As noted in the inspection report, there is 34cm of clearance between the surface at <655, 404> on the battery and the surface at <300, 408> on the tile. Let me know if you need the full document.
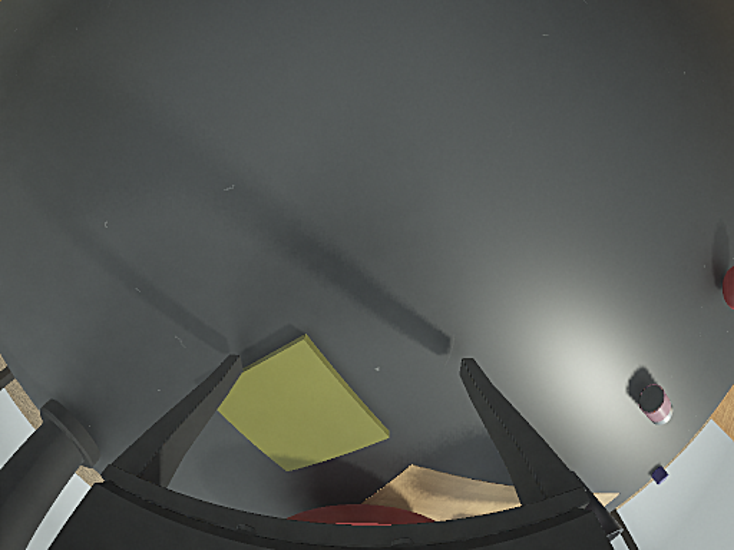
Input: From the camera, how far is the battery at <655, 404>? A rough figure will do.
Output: Roughly 17cm.
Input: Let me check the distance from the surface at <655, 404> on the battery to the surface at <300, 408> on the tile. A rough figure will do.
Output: 34cm.
